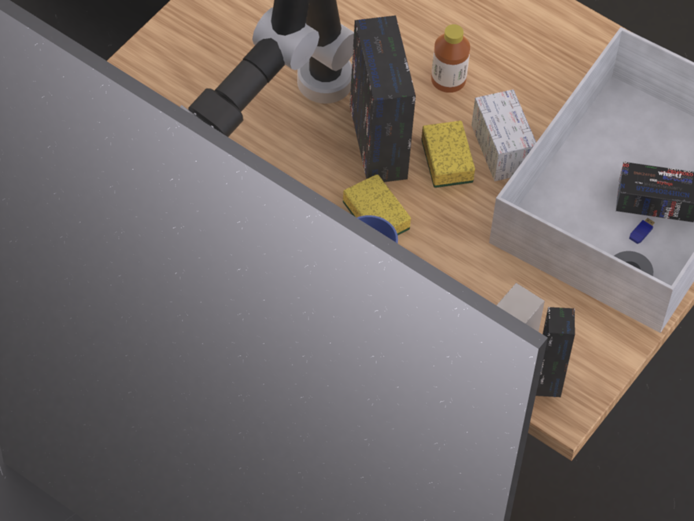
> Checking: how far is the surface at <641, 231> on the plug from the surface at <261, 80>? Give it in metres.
0.64 m.
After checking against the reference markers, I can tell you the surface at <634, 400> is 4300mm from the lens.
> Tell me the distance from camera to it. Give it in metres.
4.3 m.
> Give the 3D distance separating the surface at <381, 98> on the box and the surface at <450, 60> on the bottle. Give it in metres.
0.26 m.
